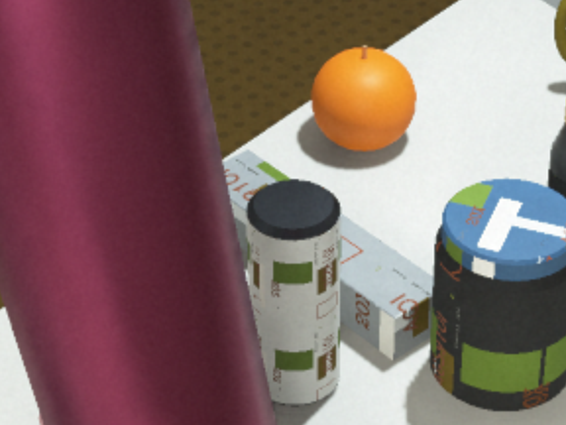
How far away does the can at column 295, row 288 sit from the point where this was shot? 1004 mm
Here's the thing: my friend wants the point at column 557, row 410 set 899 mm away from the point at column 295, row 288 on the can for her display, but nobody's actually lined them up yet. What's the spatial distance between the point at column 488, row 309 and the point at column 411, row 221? 204 mm
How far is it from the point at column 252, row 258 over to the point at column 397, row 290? 123 mm
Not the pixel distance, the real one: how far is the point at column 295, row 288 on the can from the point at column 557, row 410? 180 mm
